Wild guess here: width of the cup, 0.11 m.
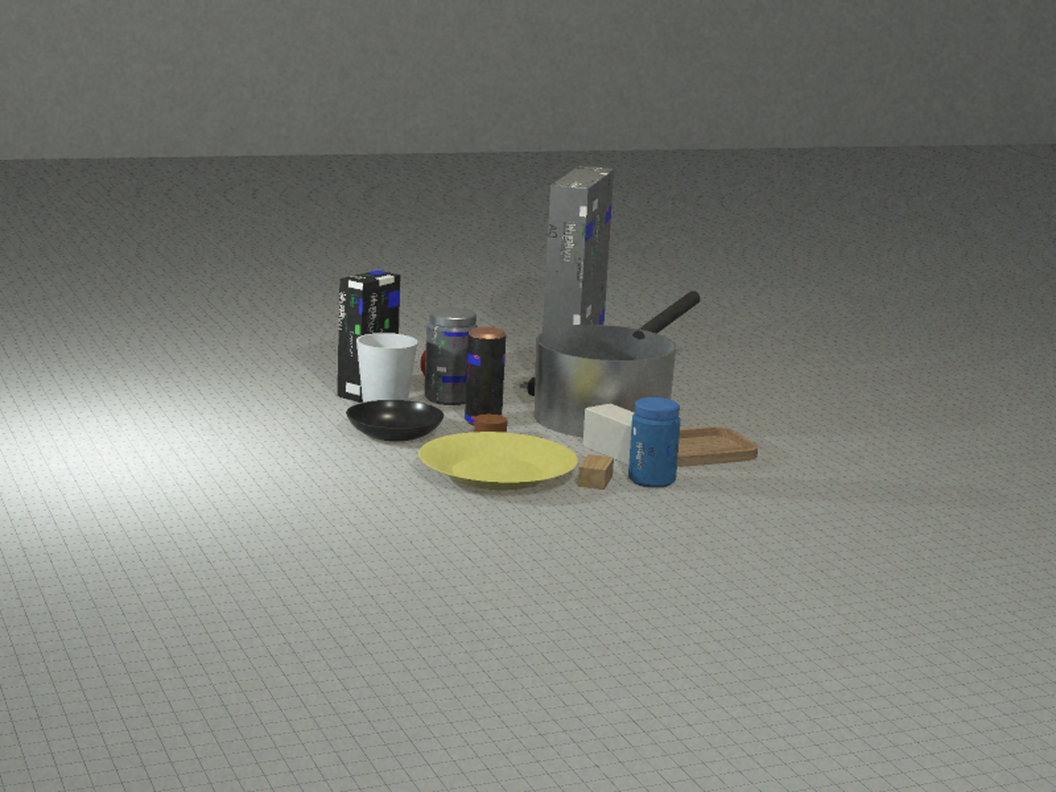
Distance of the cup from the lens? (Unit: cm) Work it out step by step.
Physical span: about 7.4 cm
Edges: (359, 368), (412, 365)
Span in the image = sqrt((412 - 359)^2 + (368 - 365)^2) = 53 px
Focal length: about 1850 px
Depth = focal length * physical span / span in the image = 1850 * 7.4 / 53 = 258.3 cm
